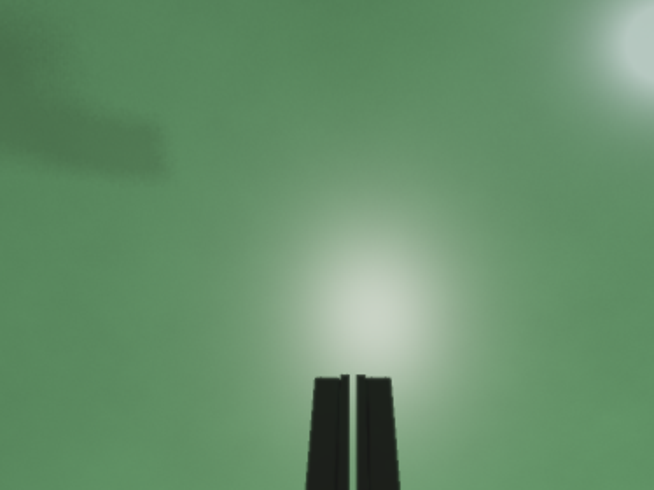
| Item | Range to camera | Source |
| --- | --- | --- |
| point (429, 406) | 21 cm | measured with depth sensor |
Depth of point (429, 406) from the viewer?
21 cm.
